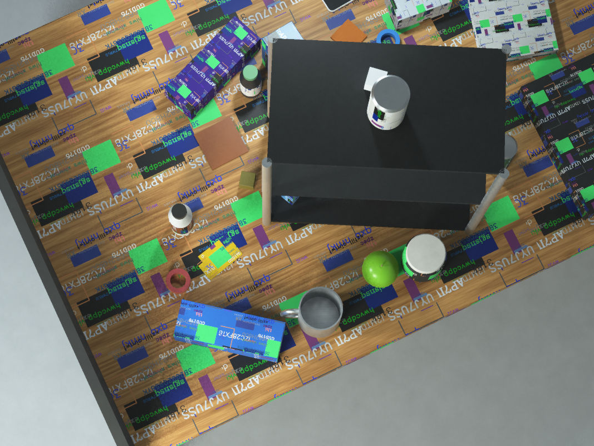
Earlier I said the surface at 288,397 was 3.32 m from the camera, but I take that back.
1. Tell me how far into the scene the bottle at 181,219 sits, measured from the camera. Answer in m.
3.24 m
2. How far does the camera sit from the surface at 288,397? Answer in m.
3.92 m
